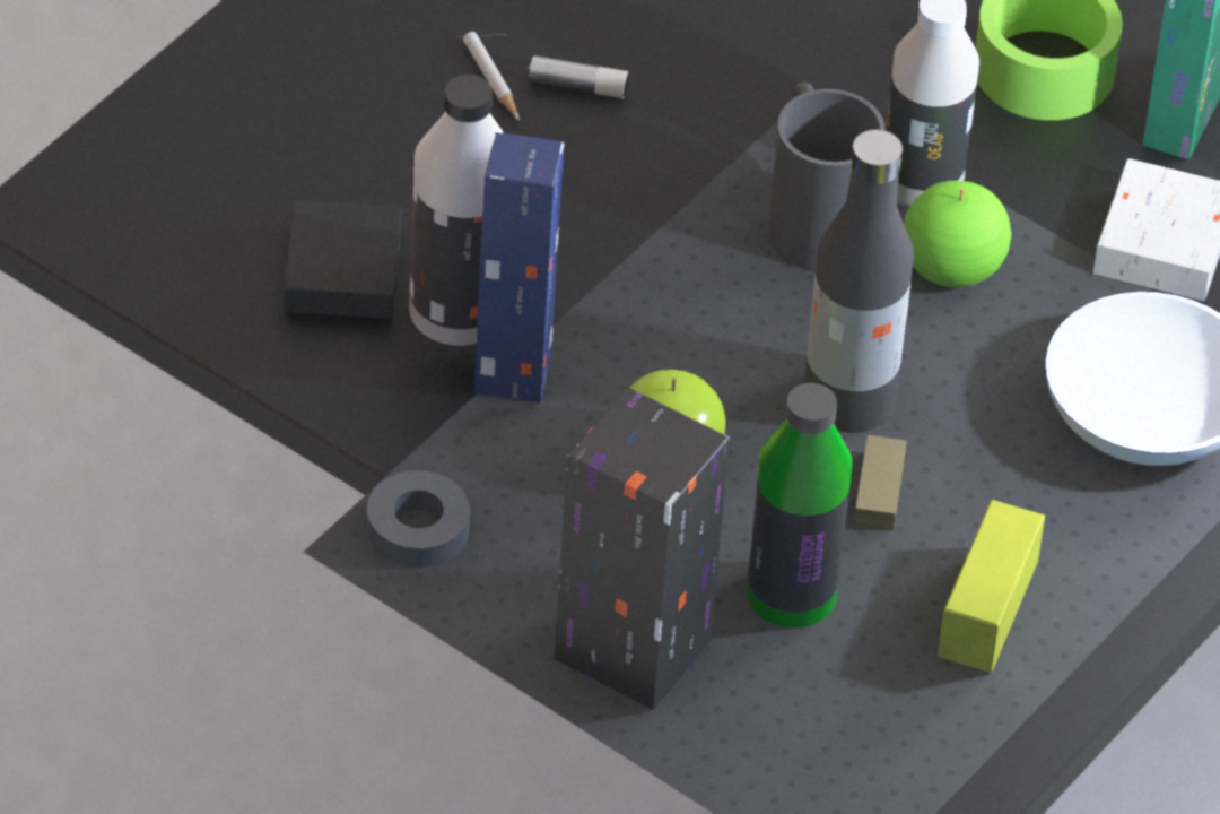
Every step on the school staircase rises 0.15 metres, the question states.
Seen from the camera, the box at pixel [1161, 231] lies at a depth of 4.05 metres.
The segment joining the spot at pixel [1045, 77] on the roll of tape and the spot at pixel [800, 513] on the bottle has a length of 0.49 metres.
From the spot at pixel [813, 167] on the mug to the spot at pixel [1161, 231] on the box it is 0.24 metres.
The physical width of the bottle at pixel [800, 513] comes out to 0.06 metres.
